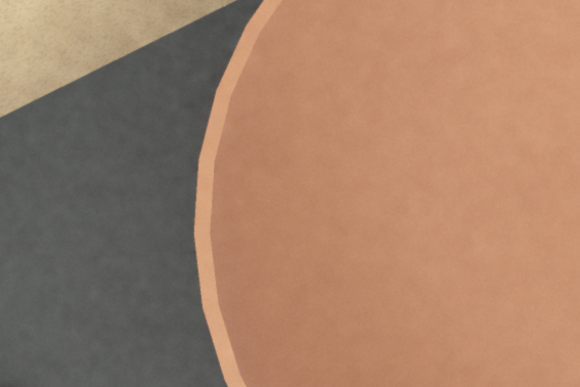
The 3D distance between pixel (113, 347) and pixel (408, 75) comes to 86 mm.
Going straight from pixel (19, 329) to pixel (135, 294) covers 26 mm.
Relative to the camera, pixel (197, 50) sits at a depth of 514 mm.
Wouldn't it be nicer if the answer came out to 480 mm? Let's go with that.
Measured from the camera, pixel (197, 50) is 514 mm away.
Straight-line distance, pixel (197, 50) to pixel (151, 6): 22 mm.
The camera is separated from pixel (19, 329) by 495 mm.
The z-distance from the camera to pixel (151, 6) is 496 mm.
